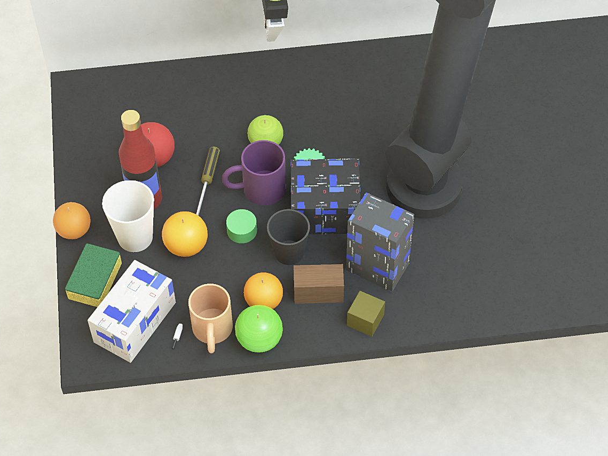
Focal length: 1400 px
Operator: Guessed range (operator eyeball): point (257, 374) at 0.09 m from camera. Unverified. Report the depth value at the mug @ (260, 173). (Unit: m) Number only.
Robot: 2.47
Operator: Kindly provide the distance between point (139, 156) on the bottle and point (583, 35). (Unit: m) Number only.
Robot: 0.9
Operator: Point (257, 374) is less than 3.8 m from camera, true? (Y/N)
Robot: Y.
